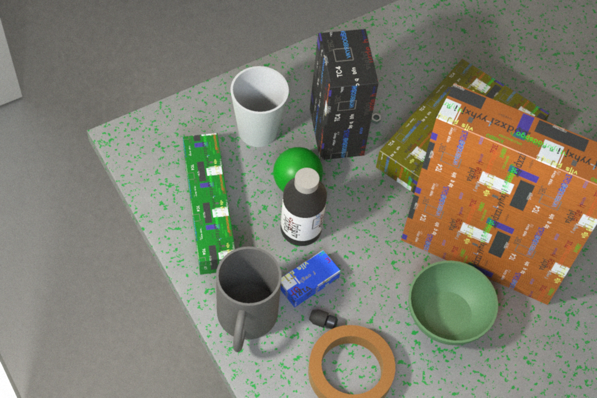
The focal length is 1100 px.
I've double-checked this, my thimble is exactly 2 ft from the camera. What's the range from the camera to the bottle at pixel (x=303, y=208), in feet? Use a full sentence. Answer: In camera coordinates, the bottle at pixel (x=303, y=208) has a depth of 4.5 ft.
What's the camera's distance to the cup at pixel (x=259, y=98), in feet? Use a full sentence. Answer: The distance from the camera to the cup at pixel (x=259, y=98) is 5 ft.
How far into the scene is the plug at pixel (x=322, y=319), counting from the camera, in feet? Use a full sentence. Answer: The distance from the camera to the plug at pixel (x=322, y=319) is 4.5 ft.
